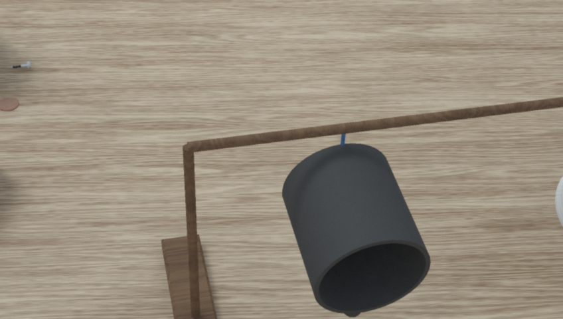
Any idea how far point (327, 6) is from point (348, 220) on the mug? 50 centimeters.
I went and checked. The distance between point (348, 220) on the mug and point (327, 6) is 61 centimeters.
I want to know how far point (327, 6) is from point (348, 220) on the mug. 61 centimeters.
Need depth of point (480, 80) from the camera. 106 centimeters.
